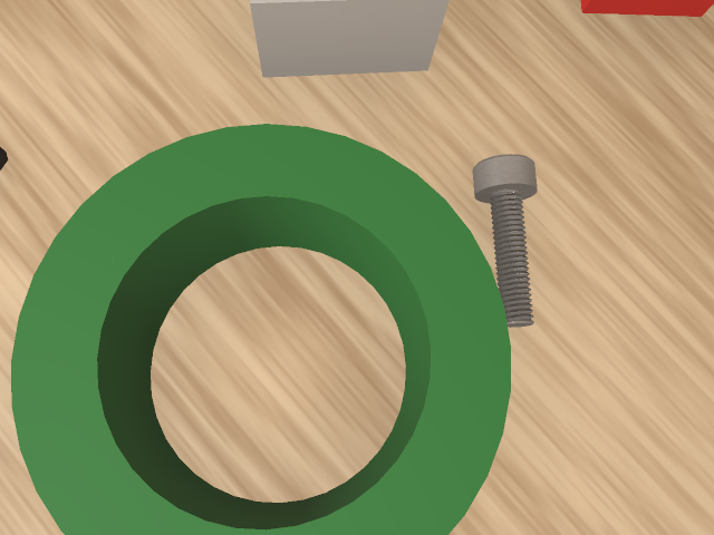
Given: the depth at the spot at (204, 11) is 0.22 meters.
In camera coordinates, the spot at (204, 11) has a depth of 0.22 meters.
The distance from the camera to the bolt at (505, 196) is 0.2 meters.
